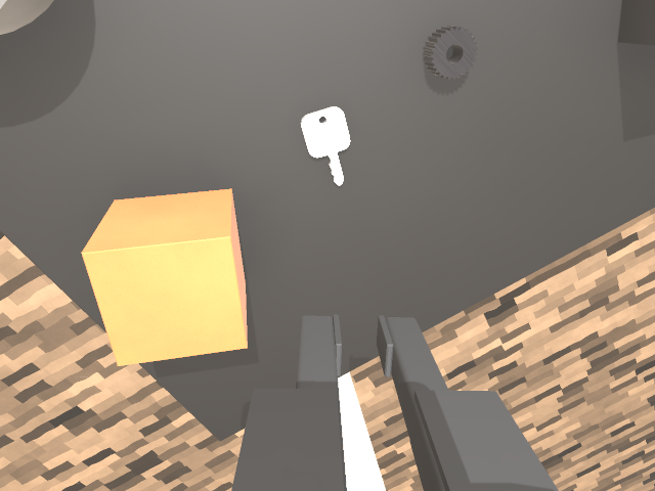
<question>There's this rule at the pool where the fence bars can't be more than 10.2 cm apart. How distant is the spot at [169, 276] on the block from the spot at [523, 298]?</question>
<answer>134.8 cm</answer>
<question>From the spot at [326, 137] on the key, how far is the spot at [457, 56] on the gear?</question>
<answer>7.9 cm</answer>
